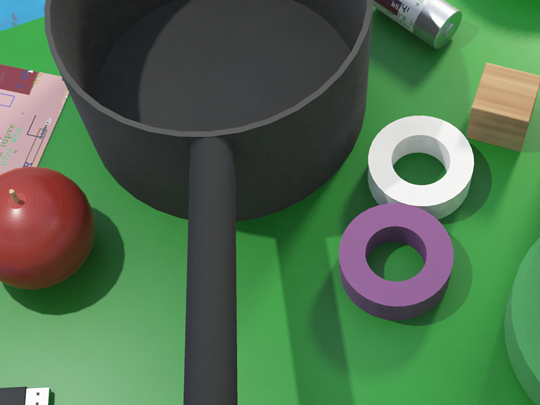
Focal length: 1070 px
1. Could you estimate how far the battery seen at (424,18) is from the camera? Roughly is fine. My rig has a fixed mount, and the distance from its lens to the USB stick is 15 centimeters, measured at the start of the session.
about 62 centimeters
